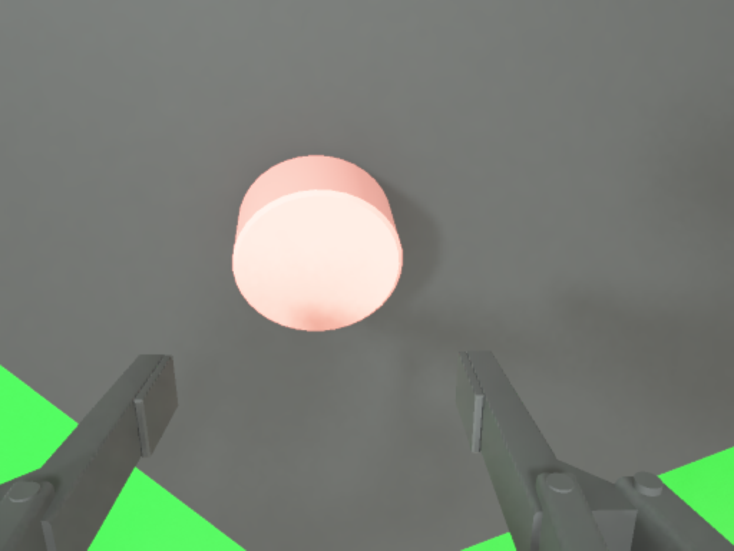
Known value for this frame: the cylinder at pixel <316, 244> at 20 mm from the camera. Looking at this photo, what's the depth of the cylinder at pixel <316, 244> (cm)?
About 20cm, going by the photo. Is 20 mm a typo?
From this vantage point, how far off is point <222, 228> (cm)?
Approximately 22.7cm.
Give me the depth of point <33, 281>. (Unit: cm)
Approximately 23.2cm.
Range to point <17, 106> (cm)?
Approximately 19.3cm.
